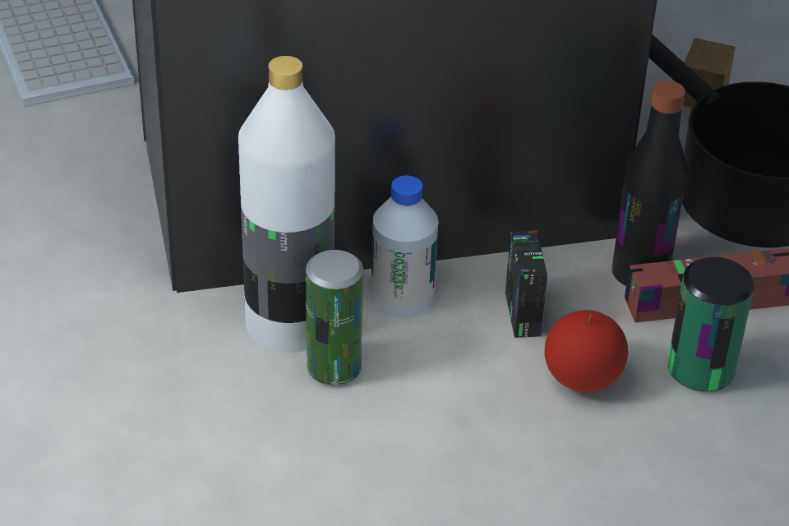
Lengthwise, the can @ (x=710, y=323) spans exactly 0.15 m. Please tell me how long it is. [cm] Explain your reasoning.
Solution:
Actual size = 15.0 cm (given)
Answer: 15.0 cm
